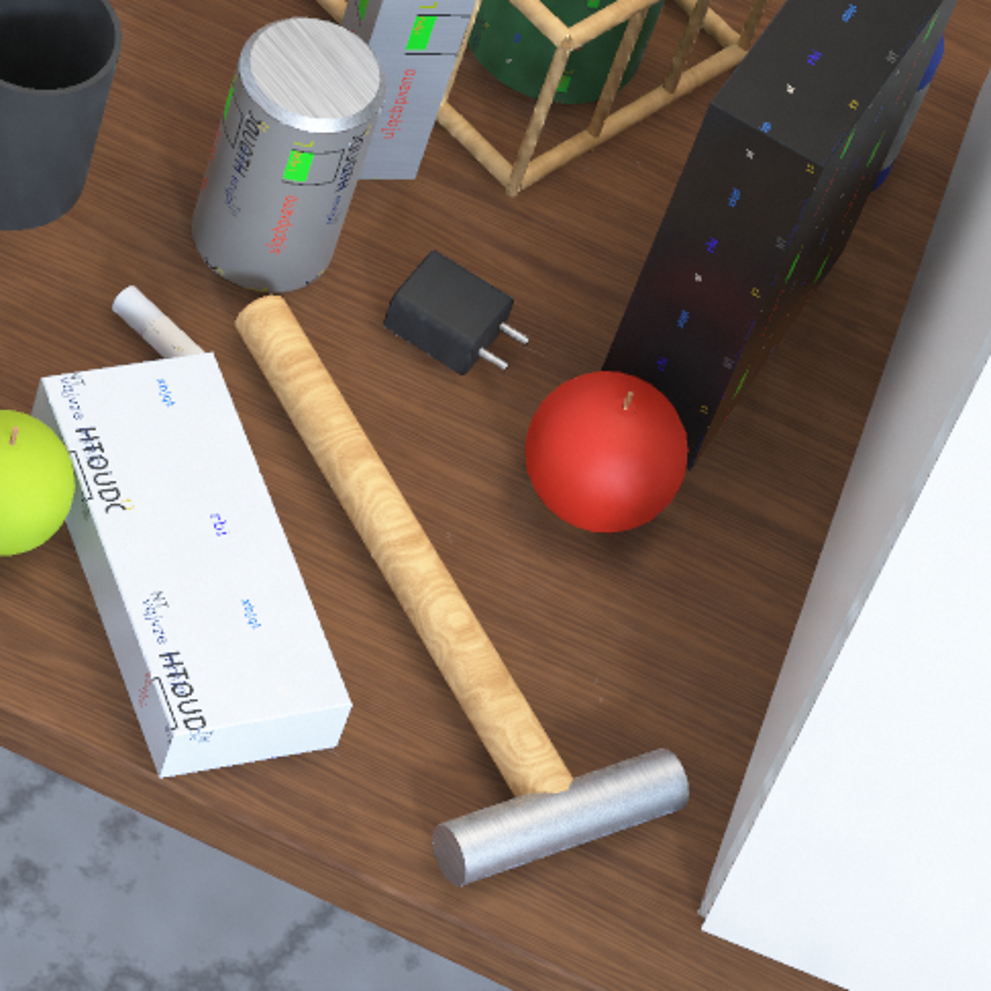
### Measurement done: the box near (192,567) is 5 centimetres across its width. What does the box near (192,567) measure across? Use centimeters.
5 centimeters.

